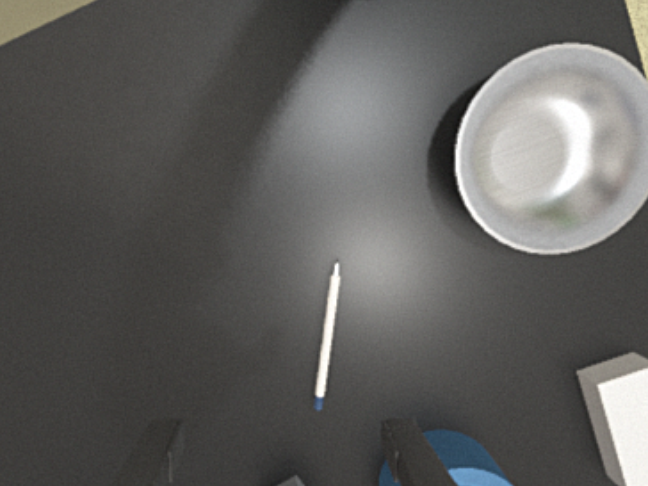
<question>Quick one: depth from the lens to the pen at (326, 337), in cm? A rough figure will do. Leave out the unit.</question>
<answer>35</answer>
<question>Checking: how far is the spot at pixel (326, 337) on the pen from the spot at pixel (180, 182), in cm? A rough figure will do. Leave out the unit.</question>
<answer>18</answer>
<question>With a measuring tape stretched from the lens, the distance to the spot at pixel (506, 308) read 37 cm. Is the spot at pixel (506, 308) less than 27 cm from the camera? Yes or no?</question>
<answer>No</answer>
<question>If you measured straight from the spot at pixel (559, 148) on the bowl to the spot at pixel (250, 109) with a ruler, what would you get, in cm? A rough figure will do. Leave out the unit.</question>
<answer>25</answer>
